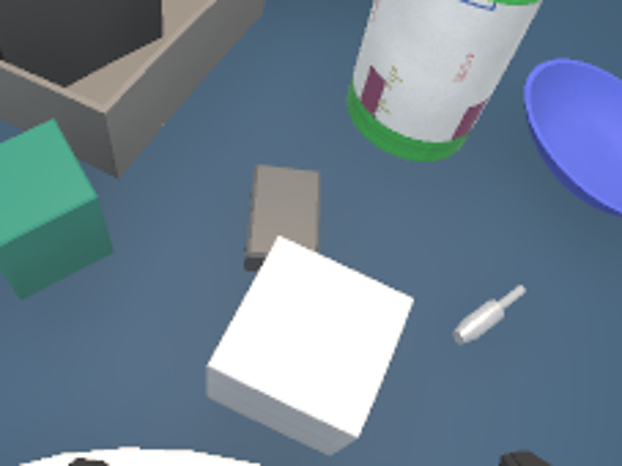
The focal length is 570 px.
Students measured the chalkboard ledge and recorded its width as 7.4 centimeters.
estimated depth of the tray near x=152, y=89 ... 21.9 centimeters
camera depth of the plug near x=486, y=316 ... 21.5 centimeters
